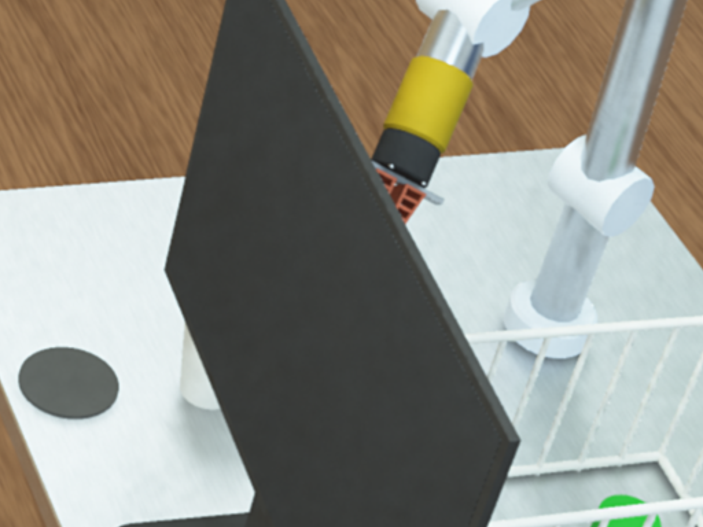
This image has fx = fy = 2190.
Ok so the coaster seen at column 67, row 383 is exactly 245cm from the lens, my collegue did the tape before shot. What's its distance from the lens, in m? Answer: The depth is 2.45 metres.
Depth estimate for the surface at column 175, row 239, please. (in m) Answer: It's 2.33 metres away.
